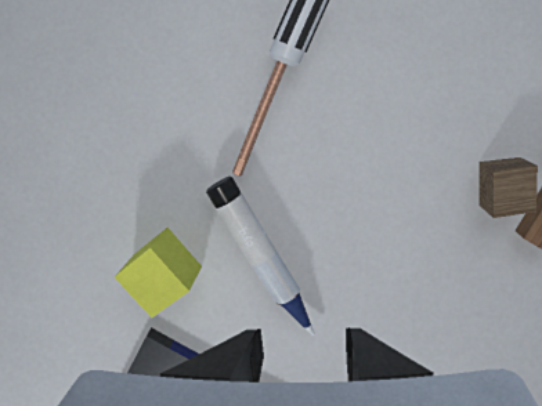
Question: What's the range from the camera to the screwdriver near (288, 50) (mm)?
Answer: 224 mm

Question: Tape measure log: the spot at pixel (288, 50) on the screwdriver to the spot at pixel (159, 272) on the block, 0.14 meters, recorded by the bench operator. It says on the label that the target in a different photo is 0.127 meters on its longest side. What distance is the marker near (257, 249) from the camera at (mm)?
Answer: 253 mm

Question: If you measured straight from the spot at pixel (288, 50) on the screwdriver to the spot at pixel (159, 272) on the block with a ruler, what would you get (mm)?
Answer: 140 mm

